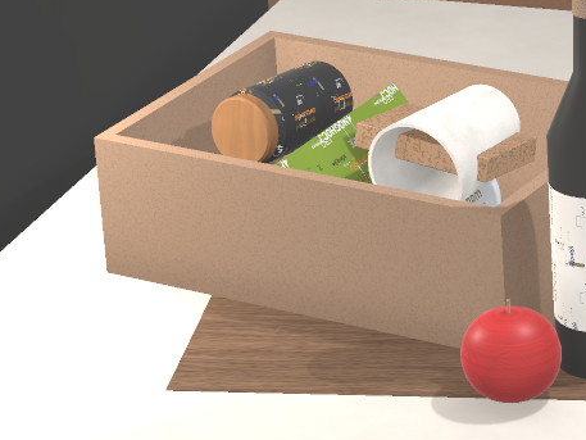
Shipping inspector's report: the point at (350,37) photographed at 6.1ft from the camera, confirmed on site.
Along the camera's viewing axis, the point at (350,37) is 6.1ft out.
